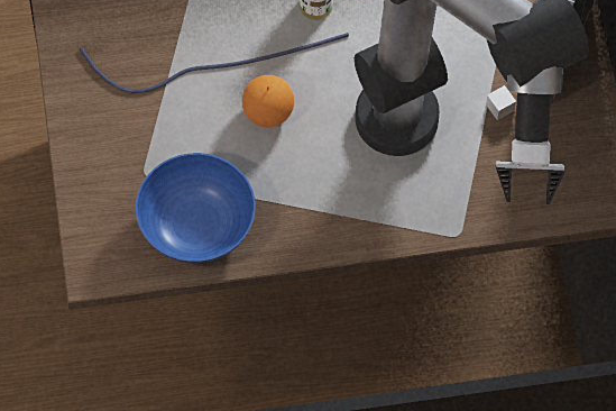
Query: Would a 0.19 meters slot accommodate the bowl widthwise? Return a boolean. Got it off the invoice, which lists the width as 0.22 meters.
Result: false
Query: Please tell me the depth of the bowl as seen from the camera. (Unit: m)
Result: ~5.17 meters
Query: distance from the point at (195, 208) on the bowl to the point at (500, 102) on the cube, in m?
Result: ~0.61 meters
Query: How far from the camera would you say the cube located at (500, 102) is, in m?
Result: ~5.24 meters
